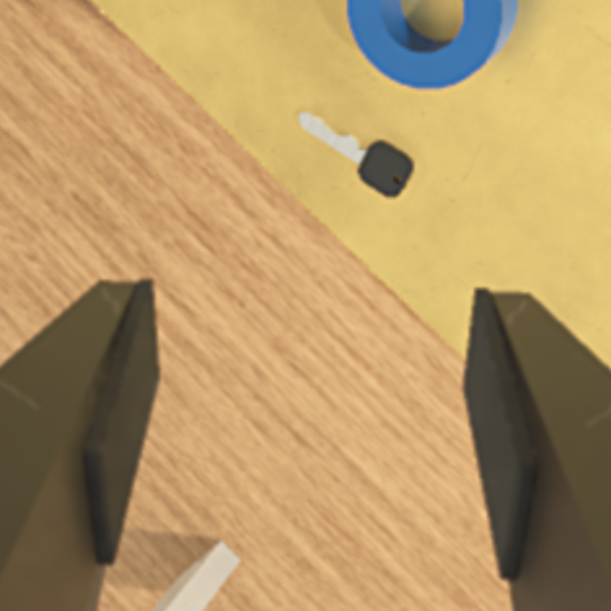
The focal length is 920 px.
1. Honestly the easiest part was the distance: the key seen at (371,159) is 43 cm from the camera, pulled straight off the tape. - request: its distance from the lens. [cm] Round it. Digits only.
43
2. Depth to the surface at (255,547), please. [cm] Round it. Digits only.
185
